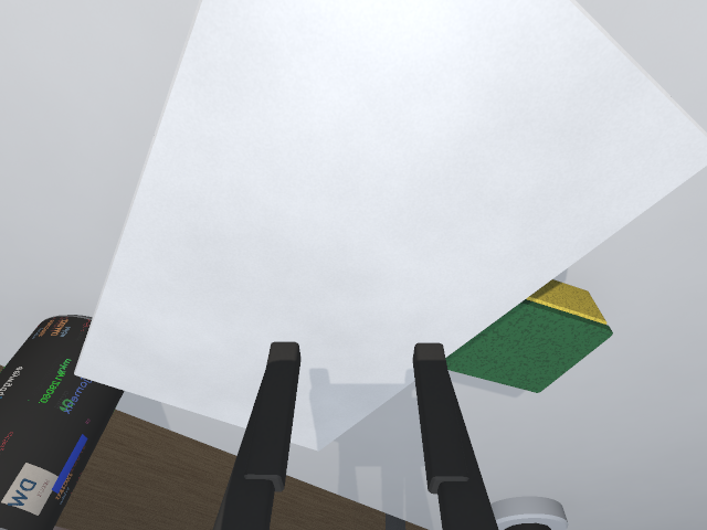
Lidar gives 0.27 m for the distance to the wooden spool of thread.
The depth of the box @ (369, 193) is 0.11 m.
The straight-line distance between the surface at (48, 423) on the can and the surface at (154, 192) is 0.17 m.
